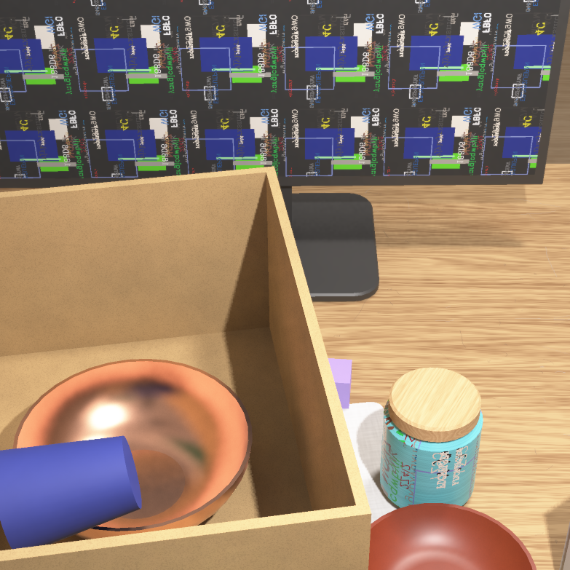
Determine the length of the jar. Around 4in.
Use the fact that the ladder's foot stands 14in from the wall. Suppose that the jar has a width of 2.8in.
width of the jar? 2.8in.
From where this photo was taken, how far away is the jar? Around 34in.
